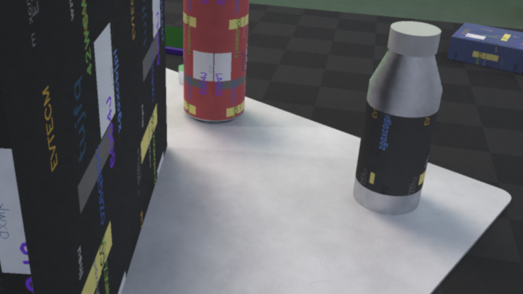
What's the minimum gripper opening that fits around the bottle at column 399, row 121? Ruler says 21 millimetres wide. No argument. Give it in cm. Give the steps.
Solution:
Actual size = 2.1 cm (given)
Answer: 2.1 cm
